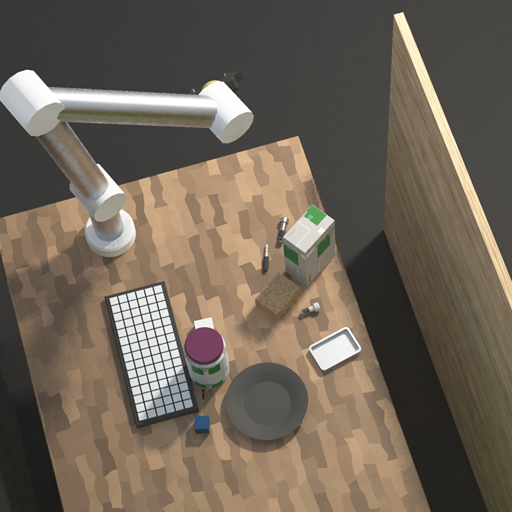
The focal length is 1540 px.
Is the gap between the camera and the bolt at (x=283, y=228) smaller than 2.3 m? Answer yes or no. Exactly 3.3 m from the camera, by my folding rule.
No
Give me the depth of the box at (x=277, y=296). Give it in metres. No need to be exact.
Approximately 3.2 m
